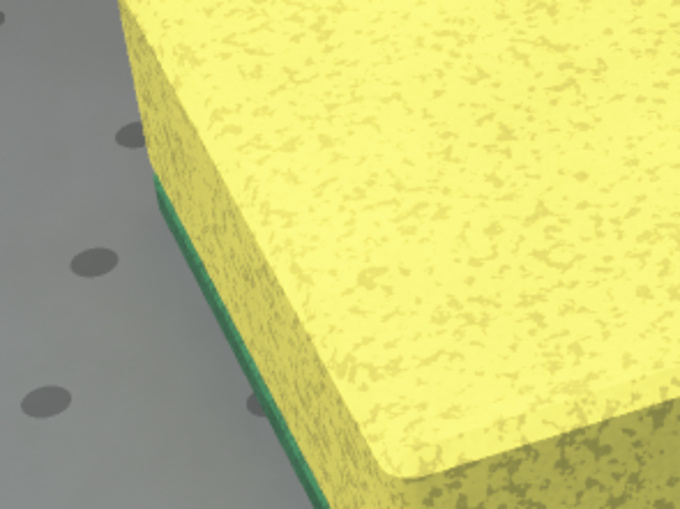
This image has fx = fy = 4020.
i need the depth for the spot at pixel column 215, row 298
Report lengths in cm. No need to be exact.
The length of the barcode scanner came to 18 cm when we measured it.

45 cm from the camera.

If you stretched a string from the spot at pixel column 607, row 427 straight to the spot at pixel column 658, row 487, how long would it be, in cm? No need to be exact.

Around 1 cm, point to point.

